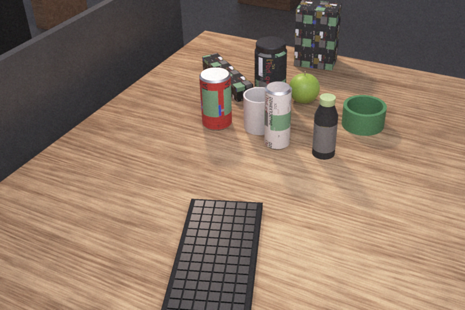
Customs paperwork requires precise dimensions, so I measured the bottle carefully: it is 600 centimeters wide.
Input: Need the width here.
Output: That 600 centimeters doesn't fit this picture. I'd estimate 4.4 centimeters.
